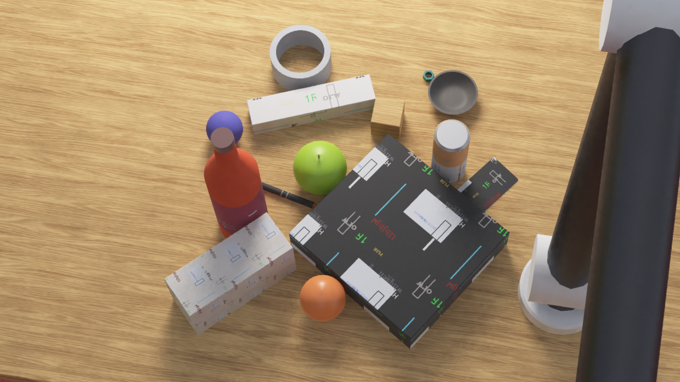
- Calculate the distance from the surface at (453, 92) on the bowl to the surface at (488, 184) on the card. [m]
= 0.17
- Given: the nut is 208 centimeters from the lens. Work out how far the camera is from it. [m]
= 2.08
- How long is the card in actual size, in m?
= 0.08
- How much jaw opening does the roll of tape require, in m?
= 0.1
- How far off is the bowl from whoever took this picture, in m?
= 2.07
